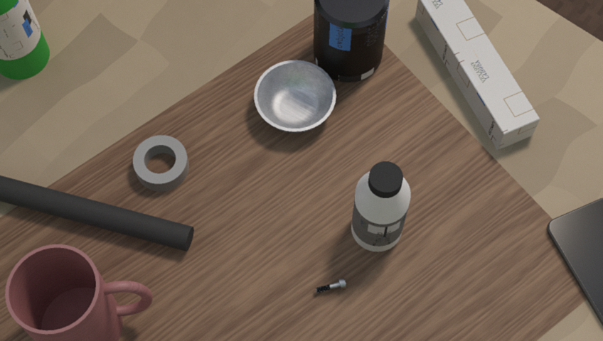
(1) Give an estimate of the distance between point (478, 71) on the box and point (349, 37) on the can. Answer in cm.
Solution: Looks like 14.4 centimeters.
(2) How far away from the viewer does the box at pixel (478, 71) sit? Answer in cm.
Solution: It's about 97.7 centimeters away.
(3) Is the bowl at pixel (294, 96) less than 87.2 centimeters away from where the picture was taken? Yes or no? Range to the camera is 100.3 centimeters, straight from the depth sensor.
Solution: No
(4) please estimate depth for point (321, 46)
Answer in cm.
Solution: That's 97.2 centimeters.
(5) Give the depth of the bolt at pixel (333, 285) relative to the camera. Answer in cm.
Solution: Depth: 91 centimeters.
